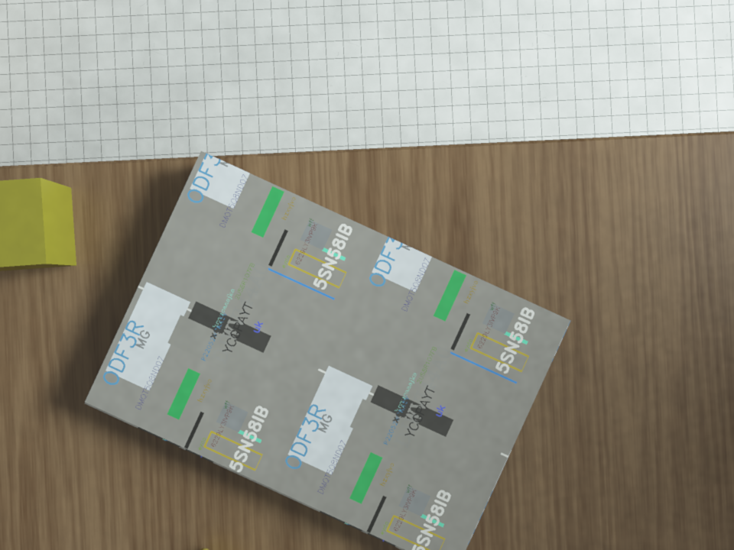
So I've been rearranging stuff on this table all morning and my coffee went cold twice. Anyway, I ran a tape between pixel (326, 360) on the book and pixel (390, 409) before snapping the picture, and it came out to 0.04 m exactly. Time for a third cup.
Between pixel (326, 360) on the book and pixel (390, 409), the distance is 0.04 m.
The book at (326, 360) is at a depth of 0.418 m.
